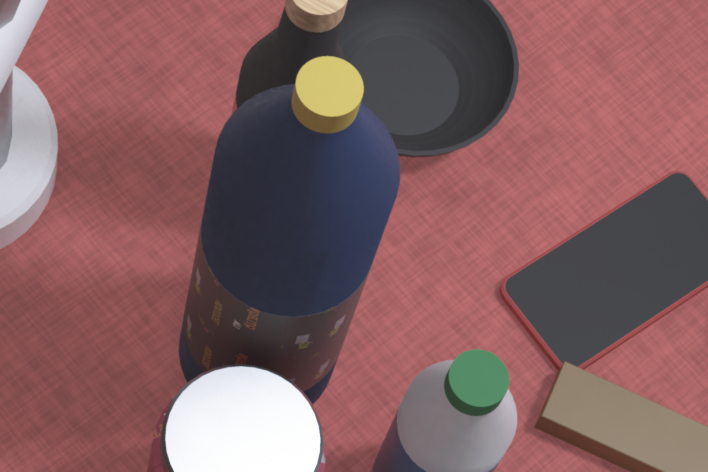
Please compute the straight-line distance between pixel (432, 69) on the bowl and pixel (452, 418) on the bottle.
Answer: 30.9cm.
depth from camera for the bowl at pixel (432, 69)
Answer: 134.7cm.
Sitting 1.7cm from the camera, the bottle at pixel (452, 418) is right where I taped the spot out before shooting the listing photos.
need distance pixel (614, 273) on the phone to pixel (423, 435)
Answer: 23.1cm.
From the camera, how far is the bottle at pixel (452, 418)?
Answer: Roughly 110.4cm. The 1.7cm figure must have the wrong number or unit.
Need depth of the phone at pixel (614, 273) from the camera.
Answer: 130.2cm.
